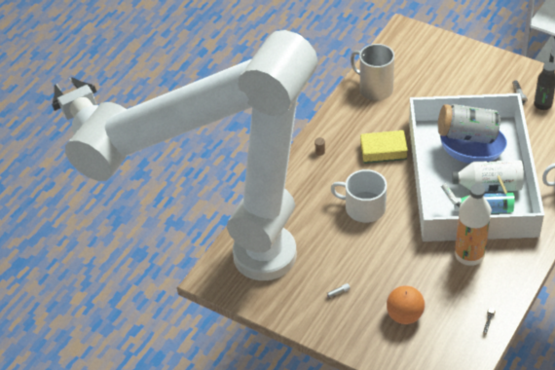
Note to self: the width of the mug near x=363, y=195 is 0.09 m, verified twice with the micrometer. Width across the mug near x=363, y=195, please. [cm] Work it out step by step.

True size ≈ 9.0 cm (your figure)
There's nothing to calculate: the width is 9.0 cm.
